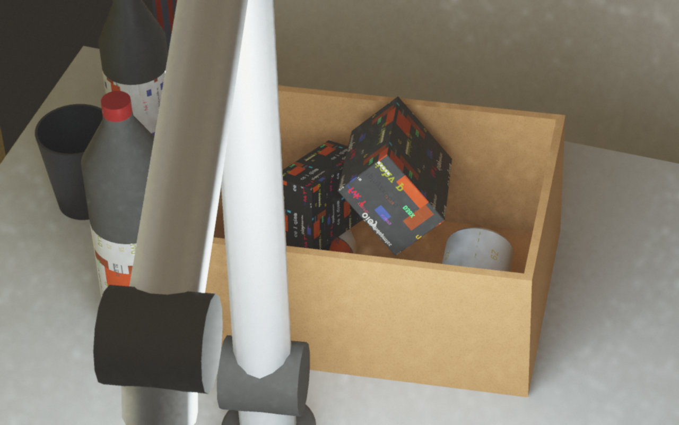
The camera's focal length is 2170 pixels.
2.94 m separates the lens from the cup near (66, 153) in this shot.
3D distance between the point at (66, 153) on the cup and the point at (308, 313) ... 0.49 m
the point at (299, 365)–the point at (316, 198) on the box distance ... 0.28 m
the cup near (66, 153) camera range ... 2.94 m
